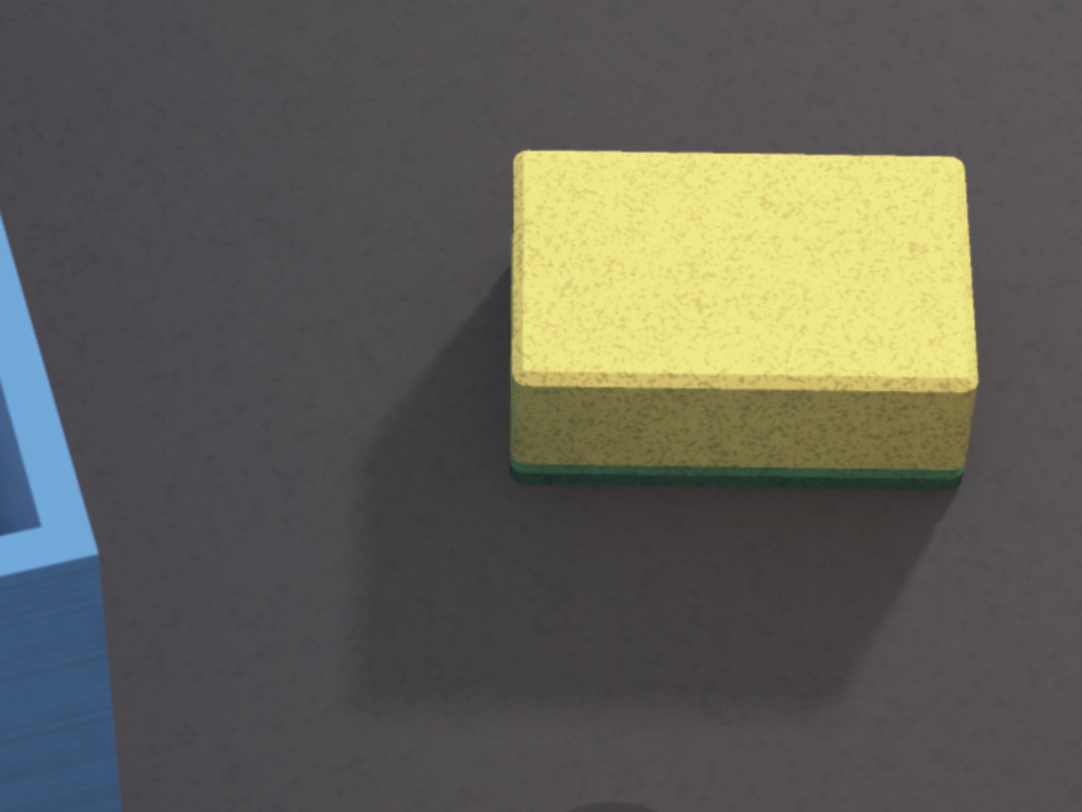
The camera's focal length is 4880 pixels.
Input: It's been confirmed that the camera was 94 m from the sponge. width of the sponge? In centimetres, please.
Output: 8.9 centimetres
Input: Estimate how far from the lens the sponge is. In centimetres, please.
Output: I think there's been a mix-up: it looks like 94 centimetres, not 94 m.
